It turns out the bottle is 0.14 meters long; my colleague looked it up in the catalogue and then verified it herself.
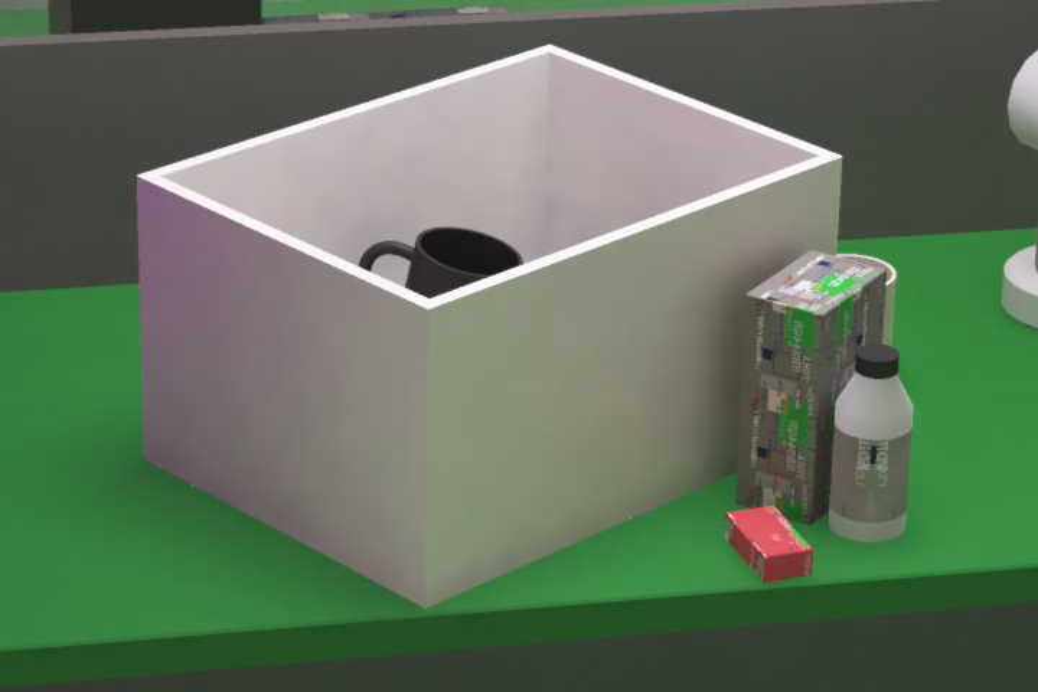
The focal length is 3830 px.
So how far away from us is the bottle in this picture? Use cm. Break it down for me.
Physical size ≈ 14.0 cm (from the question)
Opposite edges: (866, 541), (877, 344)
Size in the image = √((877 − 866)² + (541 − 344)²) = 197 px
Distance from the camera = focal length × physical size ÷ size in the image = 3830 × 14.0 ÷ 197 = 272.2 cm
